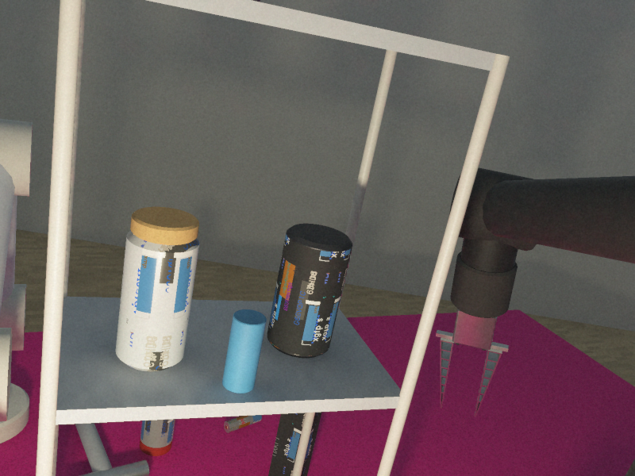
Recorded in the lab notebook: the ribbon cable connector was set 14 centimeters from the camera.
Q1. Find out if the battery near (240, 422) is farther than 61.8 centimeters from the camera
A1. yes

